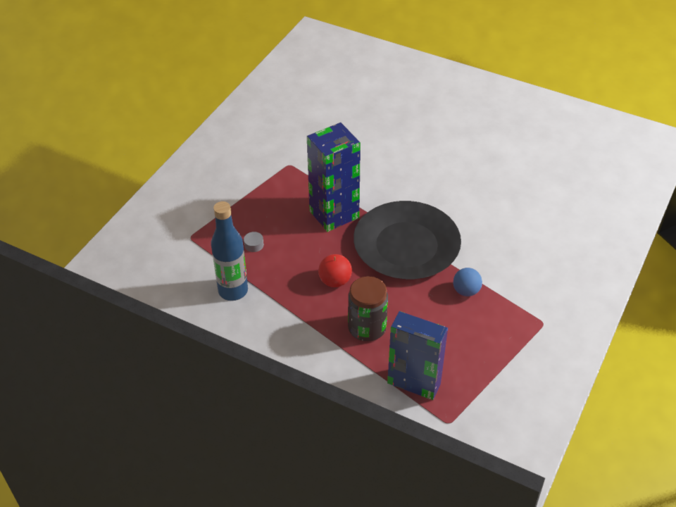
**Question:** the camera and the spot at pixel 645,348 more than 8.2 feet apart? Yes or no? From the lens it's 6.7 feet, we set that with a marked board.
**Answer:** No

